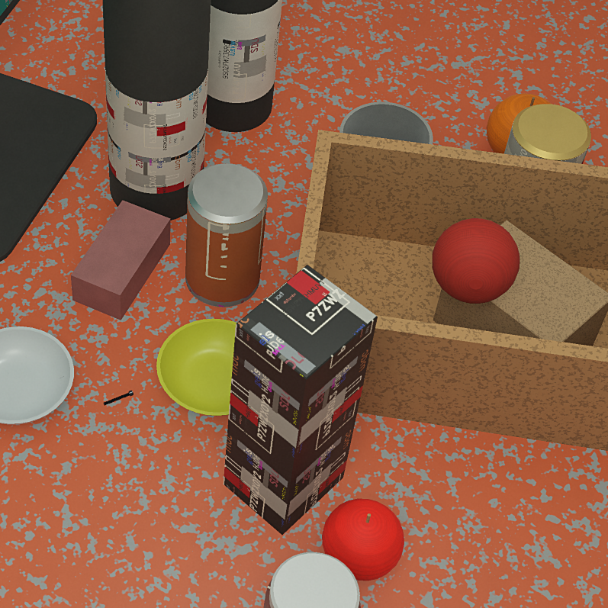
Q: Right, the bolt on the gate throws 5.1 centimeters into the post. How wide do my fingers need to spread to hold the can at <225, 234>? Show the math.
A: Distance ≈ 116.6 cm
Edge pixels: (186, 233), (263, 237)
Apparent size = √((263 − 186)² + (237 − 233)²) = 77 px
Focal length ≈ 1400 px
Physical size = distance × apparent size ÷ focal length = 116.6 × 77 ÷ 1400 = 6.4 cm
